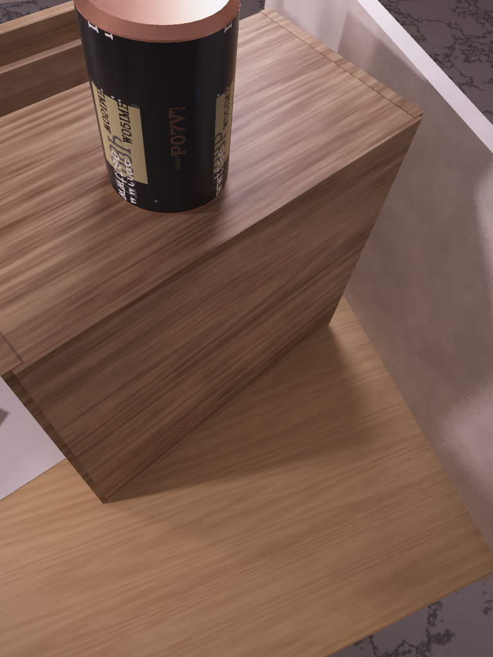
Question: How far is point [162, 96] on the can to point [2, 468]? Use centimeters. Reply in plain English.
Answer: They're about 43 cm apart.

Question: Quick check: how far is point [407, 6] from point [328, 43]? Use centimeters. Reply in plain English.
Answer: roughly 221.1 cm

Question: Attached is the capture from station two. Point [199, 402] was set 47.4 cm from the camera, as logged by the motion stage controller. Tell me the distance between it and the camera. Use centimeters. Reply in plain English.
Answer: It's 47.4 cm, as stated.

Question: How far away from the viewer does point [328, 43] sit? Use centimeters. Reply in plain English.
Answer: That's 52.5 cm.

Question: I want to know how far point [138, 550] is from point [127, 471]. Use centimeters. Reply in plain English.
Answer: 8.2 cm

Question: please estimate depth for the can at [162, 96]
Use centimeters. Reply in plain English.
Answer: The depth is 22.6 cm.

